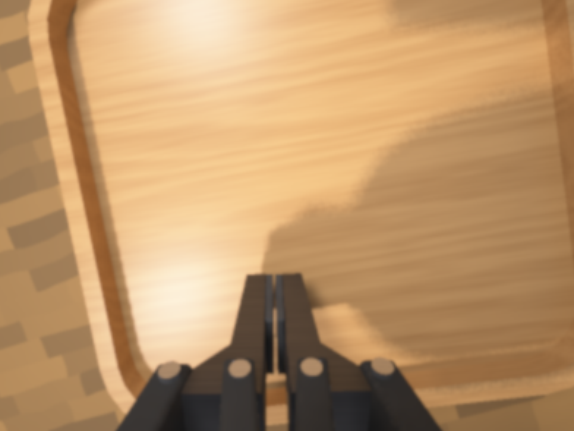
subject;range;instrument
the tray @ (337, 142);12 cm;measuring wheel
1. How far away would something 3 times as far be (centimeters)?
It works out to 36 cm.
